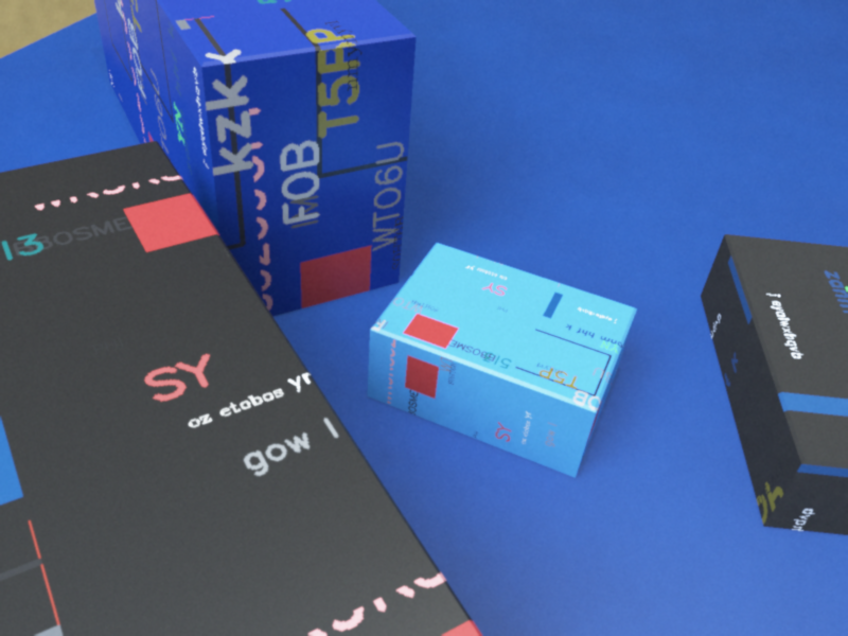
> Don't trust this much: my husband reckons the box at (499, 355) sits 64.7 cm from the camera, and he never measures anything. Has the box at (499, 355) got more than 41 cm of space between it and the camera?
no
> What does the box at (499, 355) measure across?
6.5 cm
